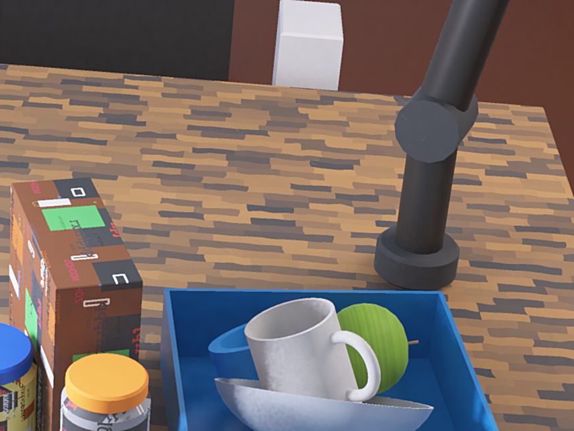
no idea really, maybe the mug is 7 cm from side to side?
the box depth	127 cm
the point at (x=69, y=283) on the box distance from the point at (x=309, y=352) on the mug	21 cm
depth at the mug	135 cm
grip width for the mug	11 cm
